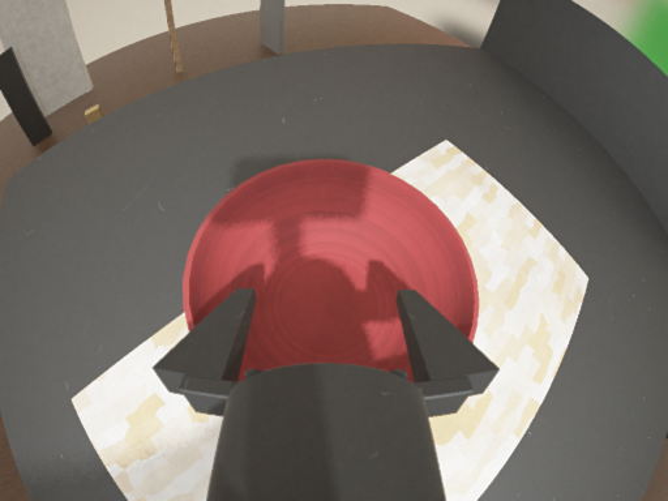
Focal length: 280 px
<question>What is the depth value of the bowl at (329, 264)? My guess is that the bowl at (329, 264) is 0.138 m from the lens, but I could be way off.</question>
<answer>roughly 0.18 m</answer>
